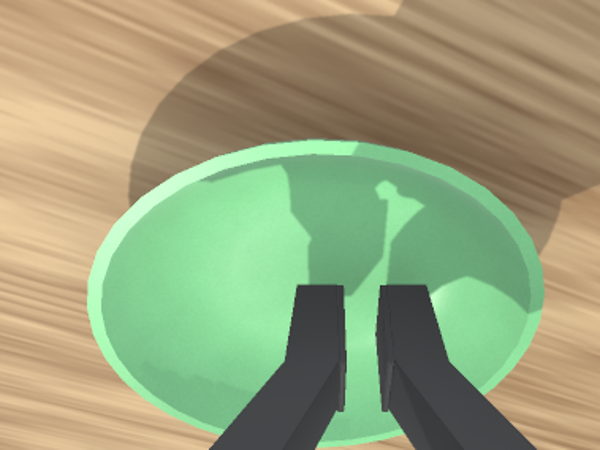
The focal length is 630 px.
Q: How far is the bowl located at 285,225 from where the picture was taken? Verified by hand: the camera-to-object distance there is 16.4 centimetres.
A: 16.4 centimetres
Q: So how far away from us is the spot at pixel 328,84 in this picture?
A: 14.2 centimetres
